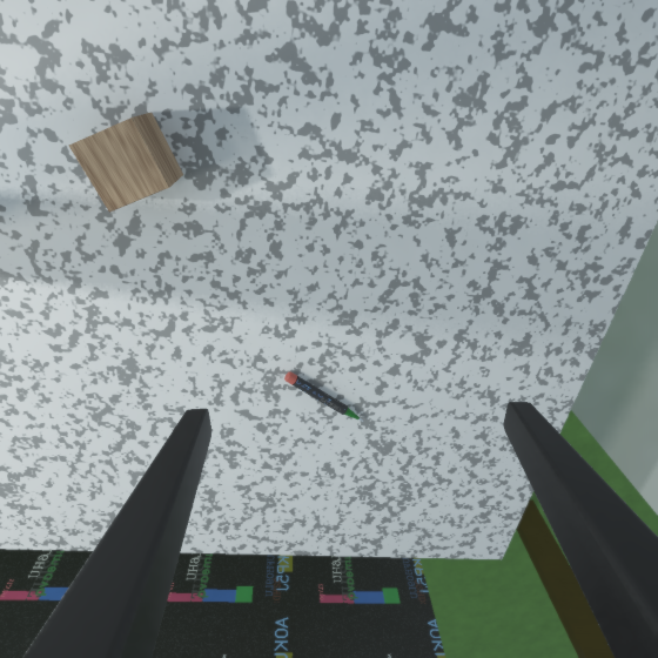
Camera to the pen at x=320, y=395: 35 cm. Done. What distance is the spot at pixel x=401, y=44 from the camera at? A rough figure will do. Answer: Depth: 25 cm.
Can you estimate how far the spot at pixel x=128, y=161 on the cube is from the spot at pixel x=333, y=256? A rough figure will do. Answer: Straight line: 13 cm.
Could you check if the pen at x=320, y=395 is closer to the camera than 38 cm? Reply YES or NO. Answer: YES.
